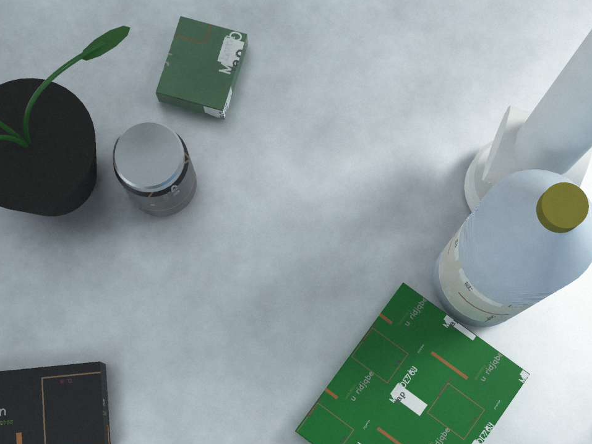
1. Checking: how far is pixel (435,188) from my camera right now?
The camera is 100.3 centimetres from pixel (435,188).
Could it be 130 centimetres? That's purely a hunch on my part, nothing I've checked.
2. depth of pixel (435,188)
That's 100.3 centimetres.
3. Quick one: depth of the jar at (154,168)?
The camera is 89.7 centimetres from the jar at (154,168).
